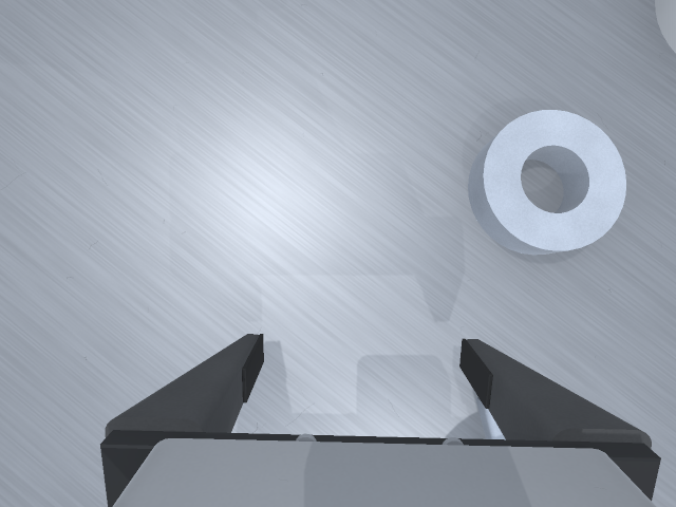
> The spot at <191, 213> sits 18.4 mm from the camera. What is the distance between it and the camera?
Roughly 18.4 centimeters. The 18.4 mm figure must have the wrong number or unit.
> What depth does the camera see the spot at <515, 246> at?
Maybe 17.8 centimeters.
